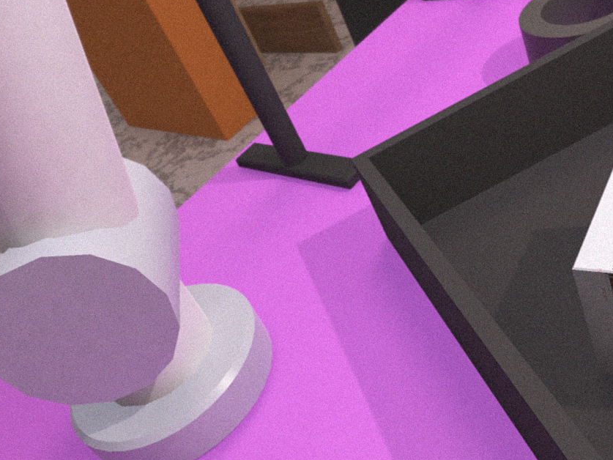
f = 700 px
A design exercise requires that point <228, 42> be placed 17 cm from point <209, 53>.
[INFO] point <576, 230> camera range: 45 cm
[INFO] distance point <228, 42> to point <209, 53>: 233 cm
